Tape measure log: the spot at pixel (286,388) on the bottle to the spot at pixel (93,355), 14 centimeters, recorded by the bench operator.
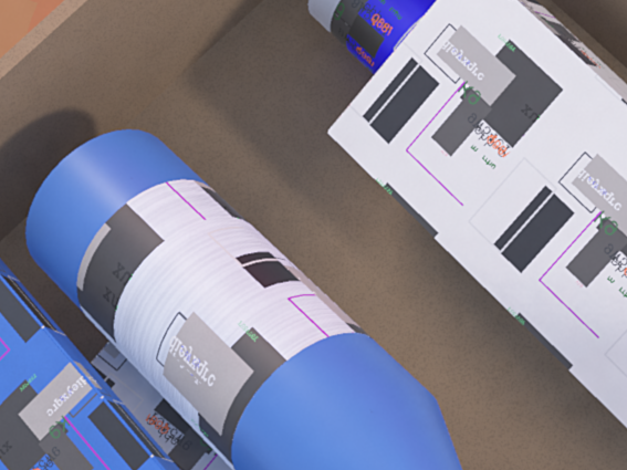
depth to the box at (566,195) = 63.3 centimeters
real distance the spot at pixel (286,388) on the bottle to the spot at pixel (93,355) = 14 centimeters
